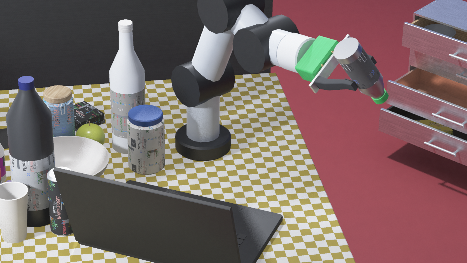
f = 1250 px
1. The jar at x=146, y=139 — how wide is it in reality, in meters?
~0.08 m
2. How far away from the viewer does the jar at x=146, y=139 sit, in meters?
~2.64 m
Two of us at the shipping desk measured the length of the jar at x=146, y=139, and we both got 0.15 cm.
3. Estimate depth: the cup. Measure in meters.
~2.42 m
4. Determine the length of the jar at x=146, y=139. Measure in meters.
Roughly 0.15 m. The 0.15 cm figure must have the wrong number or unit.
